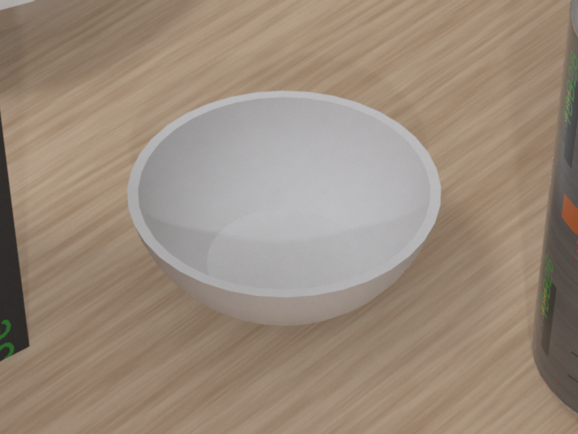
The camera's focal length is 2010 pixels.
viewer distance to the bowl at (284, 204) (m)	0.6
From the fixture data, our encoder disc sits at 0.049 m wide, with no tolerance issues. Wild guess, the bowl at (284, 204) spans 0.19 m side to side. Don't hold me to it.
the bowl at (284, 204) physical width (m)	0.086
